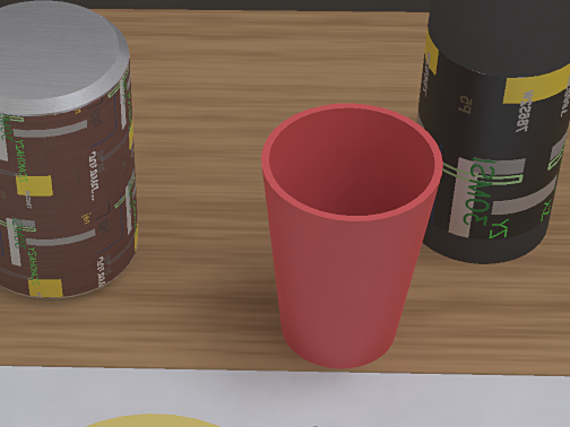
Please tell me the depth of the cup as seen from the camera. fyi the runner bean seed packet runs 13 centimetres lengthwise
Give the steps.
Real size ≈ 6.2 cm
Edges: (268, 212), (418, 255)
Apparent size = sqrt((418 - 268)^2 + (255 - 212)^2) = 156 px
Focal length ≈ 1650 px
Depth = focal length * real size / apparent size = 1650 * 6.2 / 156 = 65.6 cm
